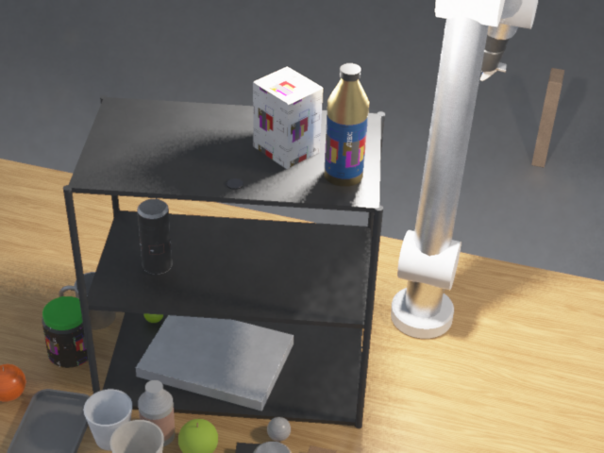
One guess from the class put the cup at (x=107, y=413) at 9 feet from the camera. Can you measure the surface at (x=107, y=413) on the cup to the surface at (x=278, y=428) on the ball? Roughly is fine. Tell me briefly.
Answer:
About 1 foot apart.
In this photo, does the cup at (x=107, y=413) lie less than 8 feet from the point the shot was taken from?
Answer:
Yes
